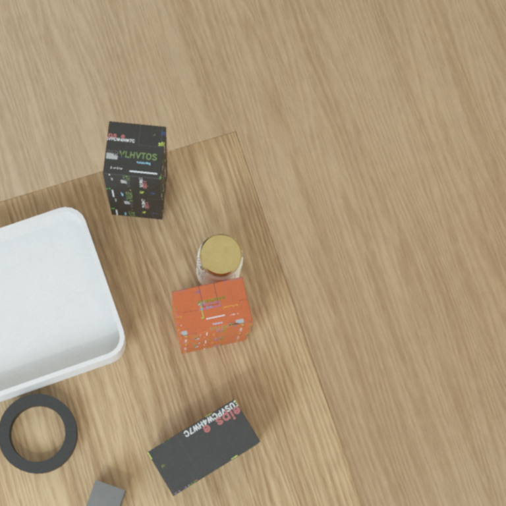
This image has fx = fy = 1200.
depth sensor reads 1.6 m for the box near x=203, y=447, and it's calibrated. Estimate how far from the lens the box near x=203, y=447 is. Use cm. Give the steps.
Depth ≈ 160.0 cm (as stated)
So the depth is 160.0 cm.
